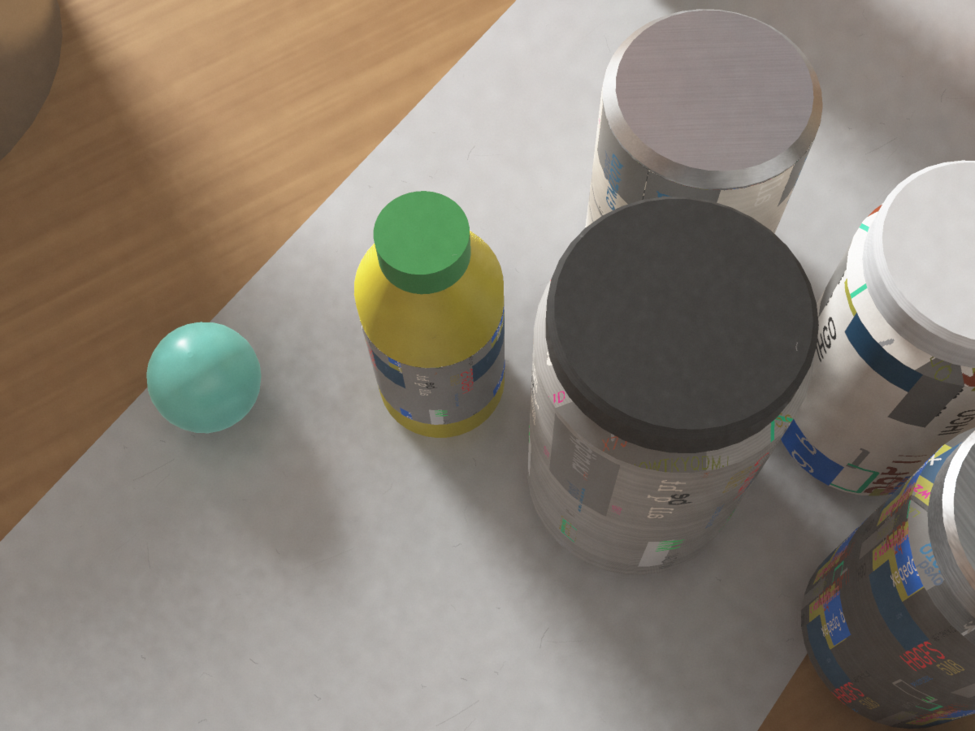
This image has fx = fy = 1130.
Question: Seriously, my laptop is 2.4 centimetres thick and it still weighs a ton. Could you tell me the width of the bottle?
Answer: 4.9 centimetres.

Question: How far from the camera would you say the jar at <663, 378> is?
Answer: 29.8 centimetres.

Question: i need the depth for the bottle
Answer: 36.4 centimetres.

